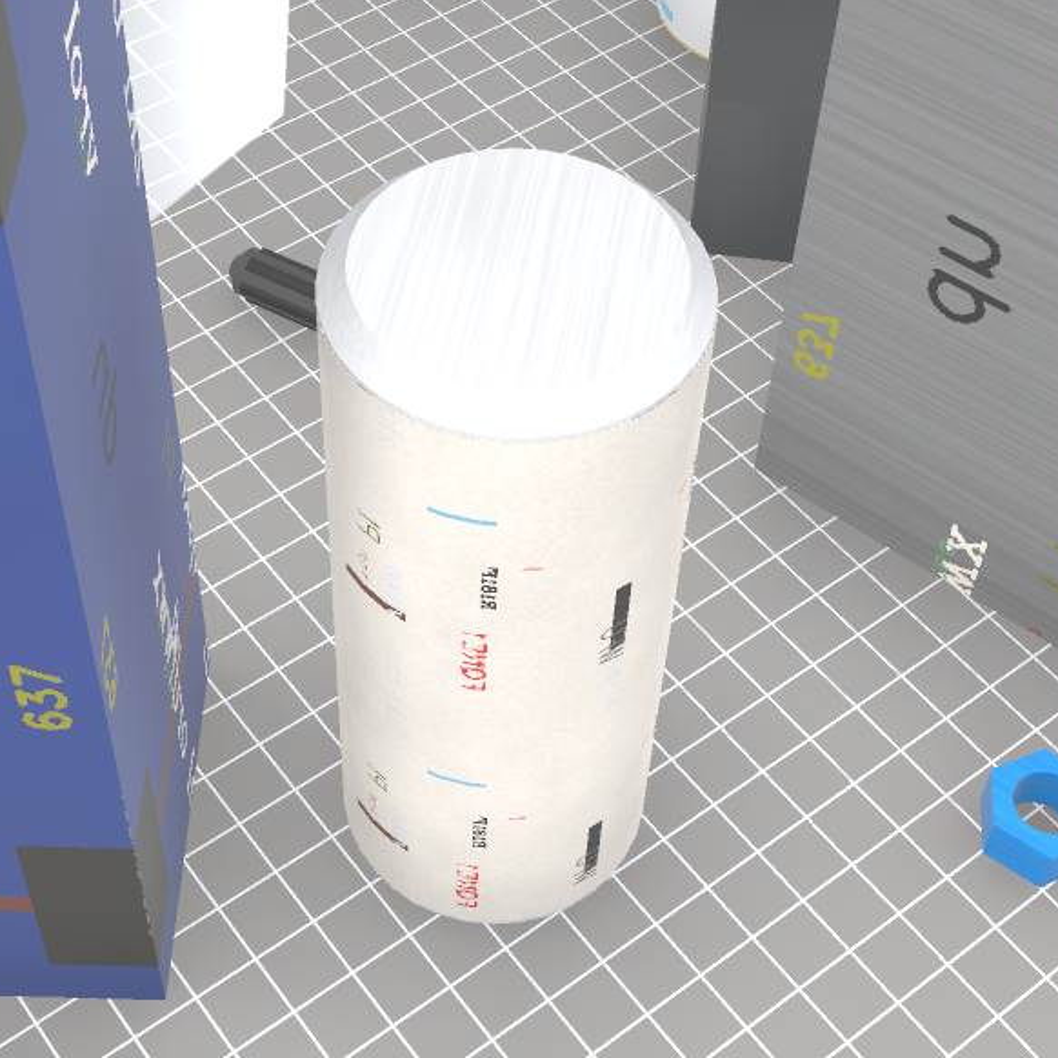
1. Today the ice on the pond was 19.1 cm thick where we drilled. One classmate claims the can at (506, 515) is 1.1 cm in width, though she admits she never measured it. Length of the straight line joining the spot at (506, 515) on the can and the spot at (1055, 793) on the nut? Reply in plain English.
About 15.1 cm, straight-line.
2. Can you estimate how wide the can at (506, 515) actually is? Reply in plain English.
It's about 5.1 cm across.
